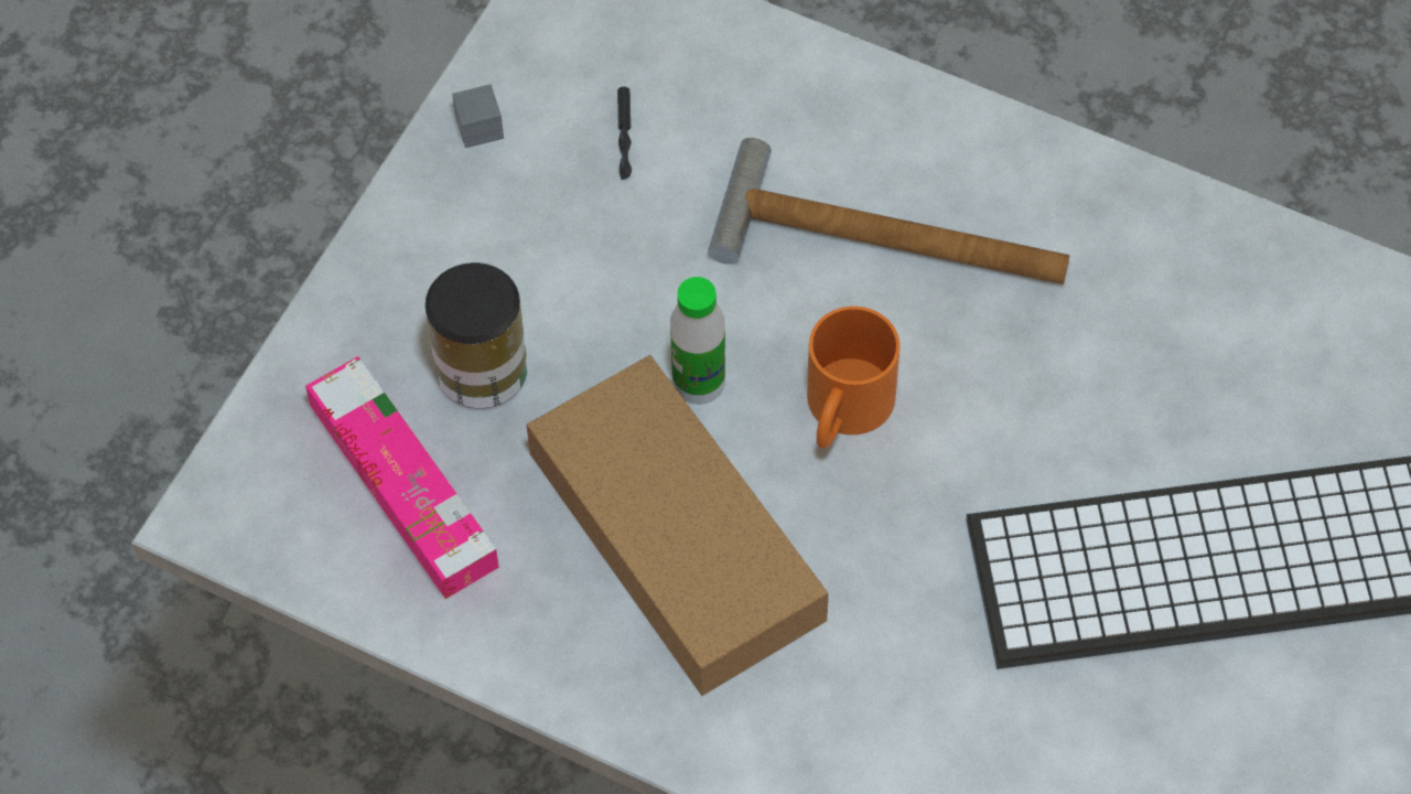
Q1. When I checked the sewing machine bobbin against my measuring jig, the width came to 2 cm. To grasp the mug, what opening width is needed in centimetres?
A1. 7 cm

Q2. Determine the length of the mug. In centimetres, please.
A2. 10 cm

